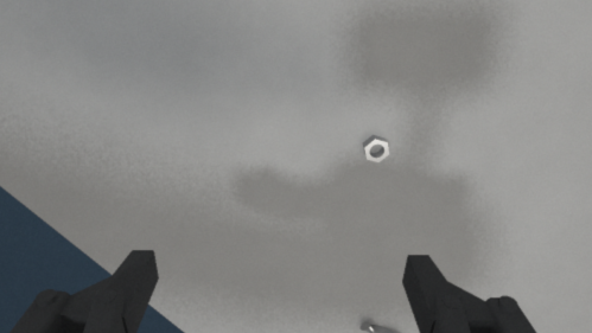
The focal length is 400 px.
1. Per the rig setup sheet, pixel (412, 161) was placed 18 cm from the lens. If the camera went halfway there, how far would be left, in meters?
0.09
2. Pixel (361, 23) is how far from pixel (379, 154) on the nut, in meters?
0.056
